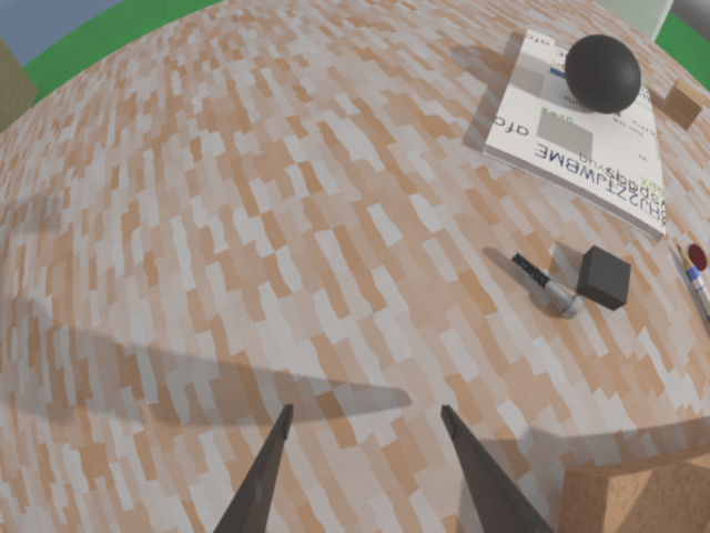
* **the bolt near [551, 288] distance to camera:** 16.7 cm.
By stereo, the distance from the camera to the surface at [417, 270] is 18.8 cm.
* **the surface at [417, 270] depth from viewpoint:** 18.8 cm.
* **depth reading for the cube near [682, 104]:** 22 cm.
